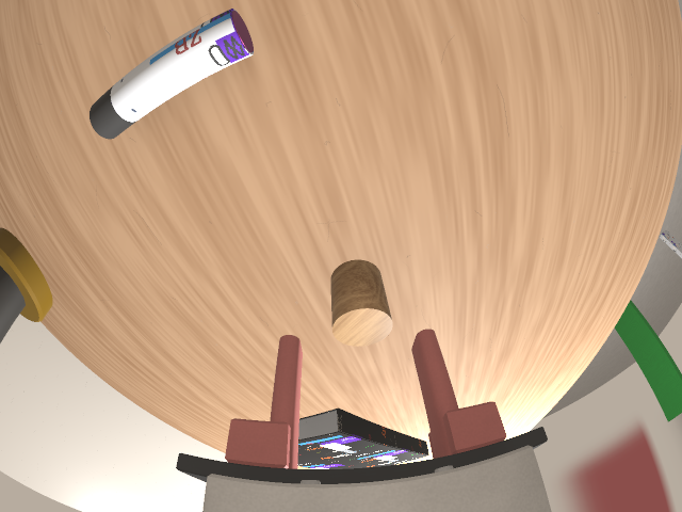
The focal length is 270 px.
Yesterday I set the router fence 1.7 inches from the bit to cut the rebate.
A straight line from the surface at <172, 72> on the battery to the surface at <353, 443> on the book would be 12.3 inches long.
